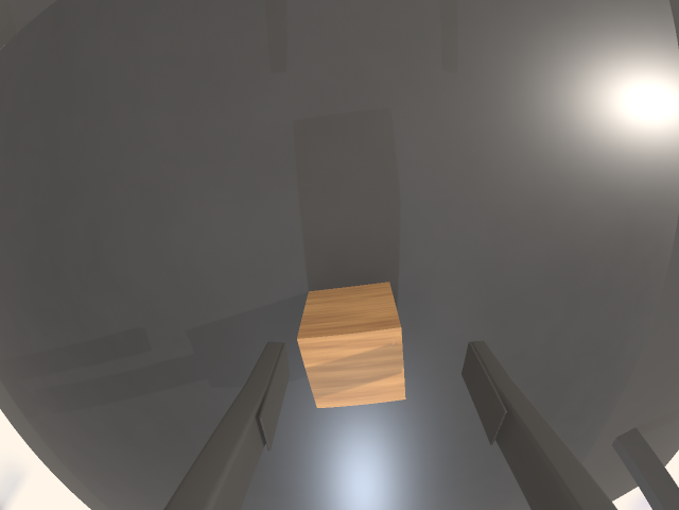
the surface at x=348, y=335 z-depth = 14 cm
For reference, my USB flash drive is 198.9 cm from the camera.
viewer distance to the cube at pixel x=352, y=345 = 14.2 cm
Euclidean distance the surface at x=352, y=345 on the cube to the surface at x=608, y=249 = 19.3 cm
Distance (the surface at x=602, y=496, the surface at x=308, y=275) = 16.9 cm
